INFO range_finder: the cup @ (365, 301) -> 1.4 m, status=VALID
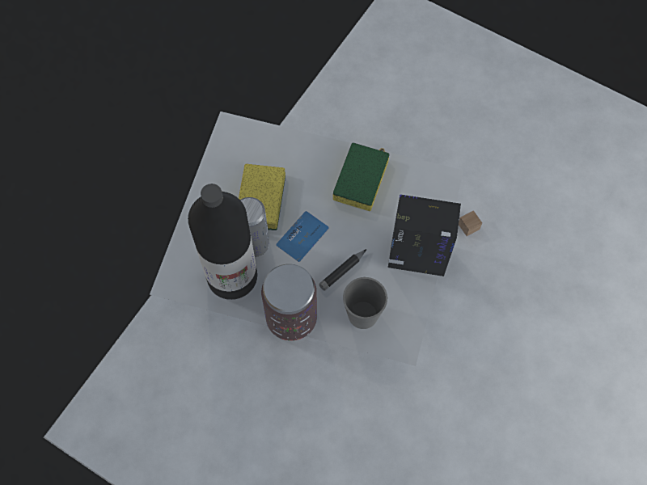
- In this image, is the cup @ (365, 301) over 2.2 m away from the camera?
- No
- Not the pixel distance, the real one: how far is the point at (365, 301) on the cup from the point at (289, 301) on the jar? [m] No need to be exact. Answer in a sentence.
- In the real scene, the point at (365, 301) on the cup and the point at (289, 301) on the jar are separated by 0.2 m, point to point.
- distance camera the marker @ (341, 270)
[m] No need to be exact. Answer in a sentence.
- The distance from the camera to the marker @ (341, 270) is 1.4 m.
